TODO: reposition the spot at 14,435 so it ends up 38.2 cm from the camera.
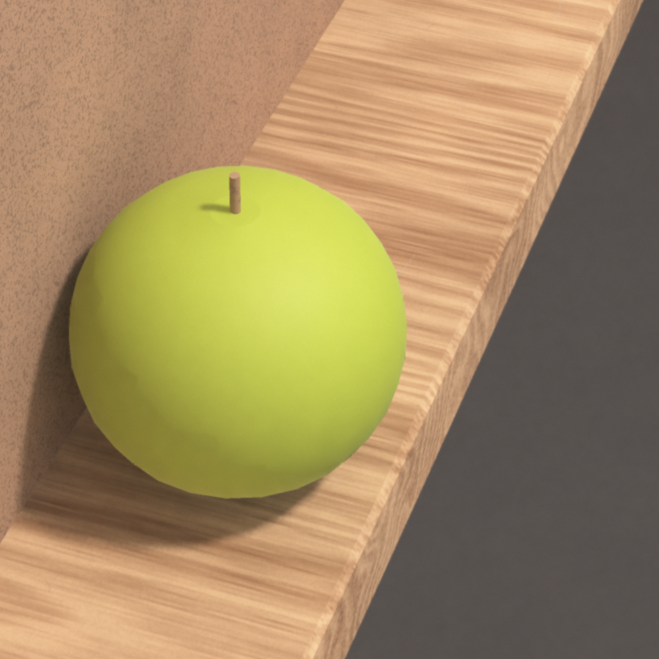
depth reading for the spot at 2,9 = 47.2 cm.
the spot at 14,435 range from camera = 53.4 cm.
